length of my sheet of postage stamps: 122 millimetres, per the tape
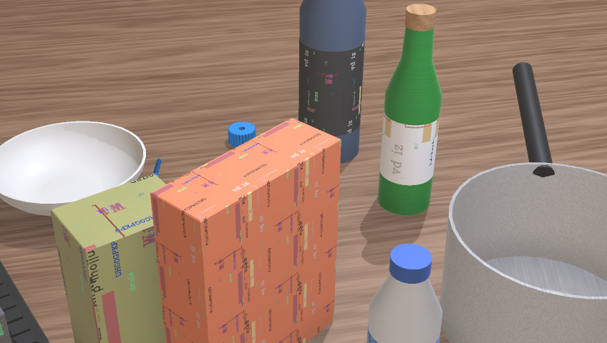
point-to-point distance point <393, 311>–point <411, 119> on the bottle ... 309 millimetres.
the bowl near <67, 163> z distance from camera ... 1007 millimetres.
